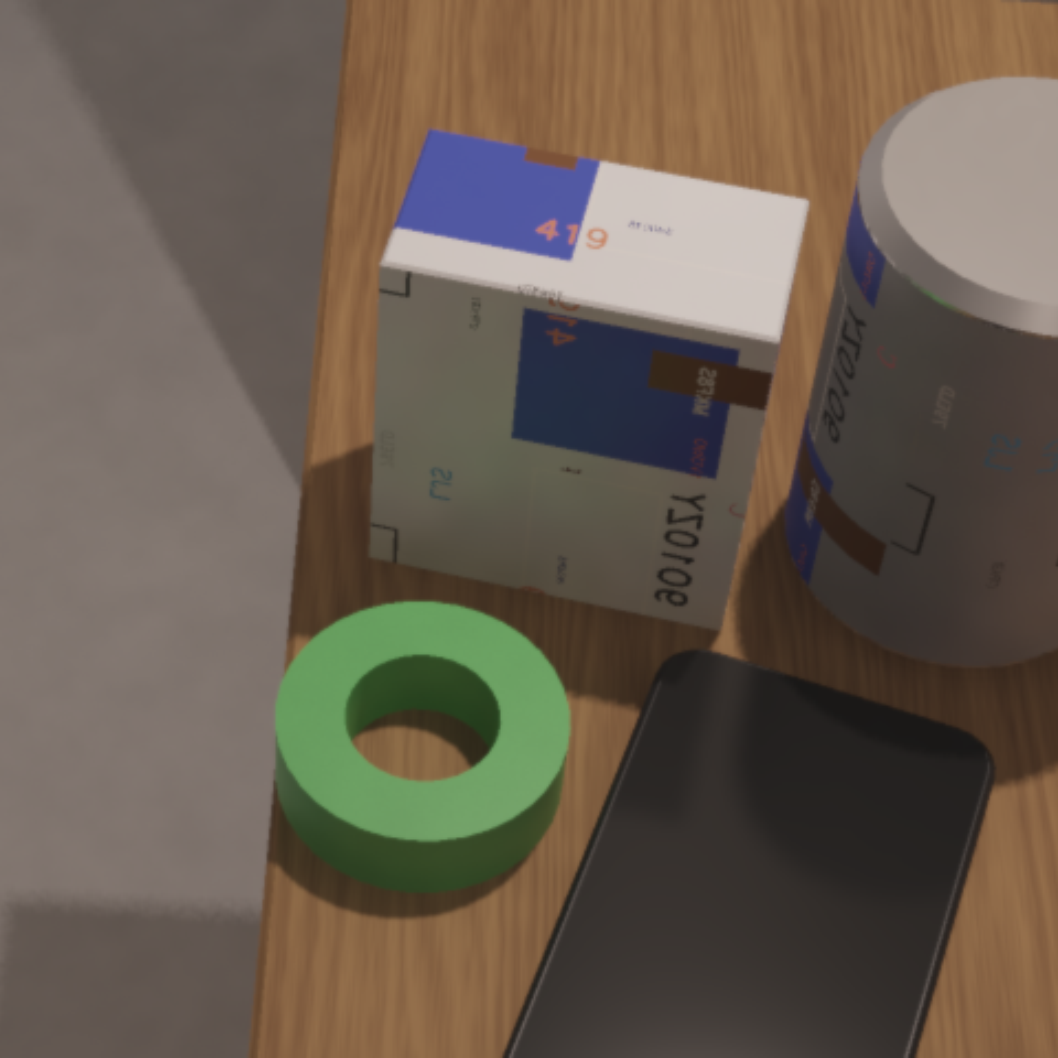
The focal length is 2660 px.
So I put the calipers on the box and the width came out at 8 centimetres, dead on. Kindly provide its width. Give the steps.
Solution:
Real size ≈ 8.0 cm, as given
Answer: 8.0 cm
